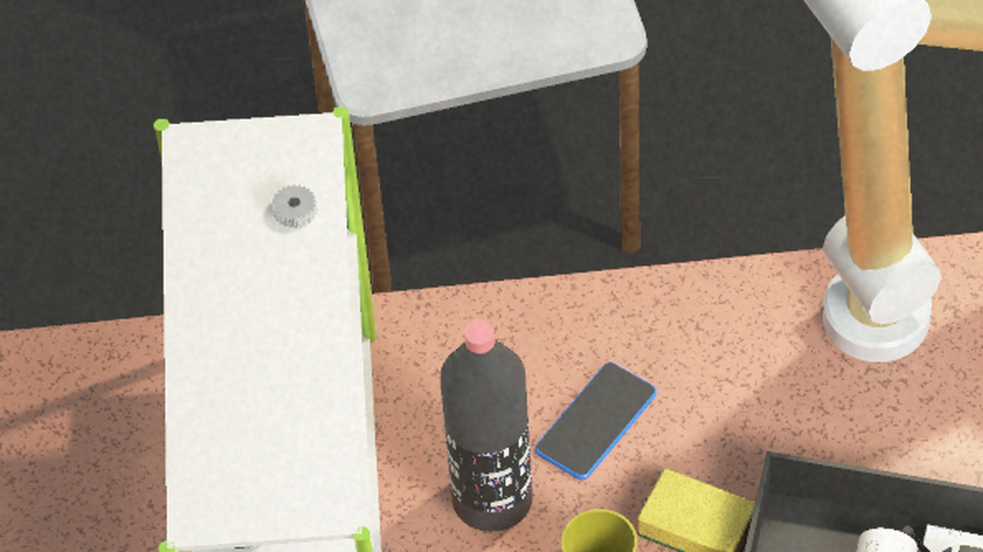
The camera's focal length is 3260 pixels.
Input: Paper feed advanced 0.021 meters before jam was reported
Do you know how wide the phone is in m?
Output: 0.07 meters
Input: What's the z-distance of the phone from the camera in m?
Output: 3.58 meters
